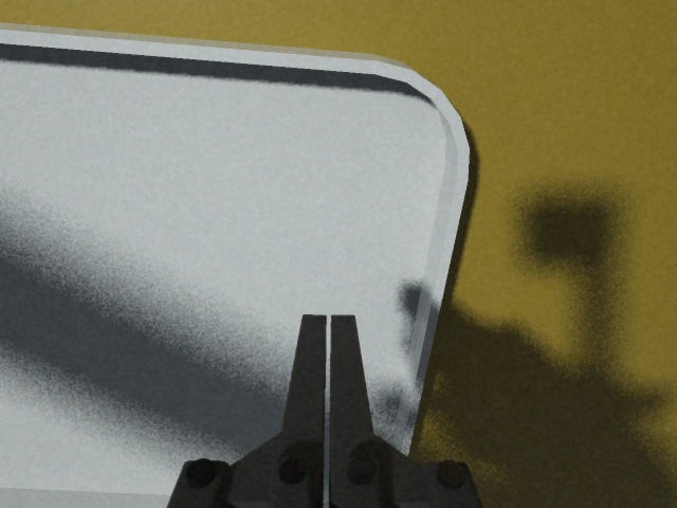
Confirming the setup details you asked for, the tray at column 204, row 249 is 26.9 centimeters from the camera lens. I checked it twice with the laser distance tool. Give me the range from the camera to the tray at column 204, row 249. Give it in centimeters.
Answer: 26.9
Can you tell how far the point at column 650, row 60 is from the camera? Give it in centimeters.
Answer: 22.7
